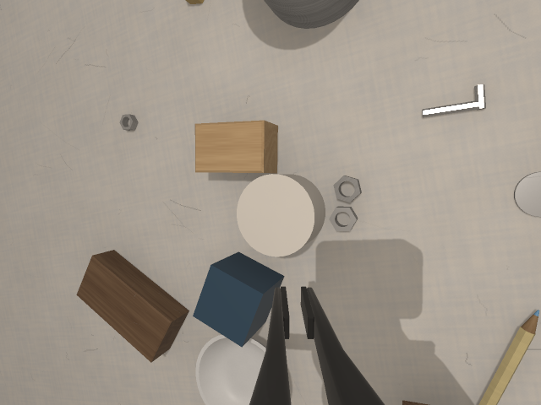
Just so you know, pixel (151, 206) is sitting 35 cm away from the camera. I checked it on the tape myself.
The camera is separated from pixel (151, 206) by 35 cm.
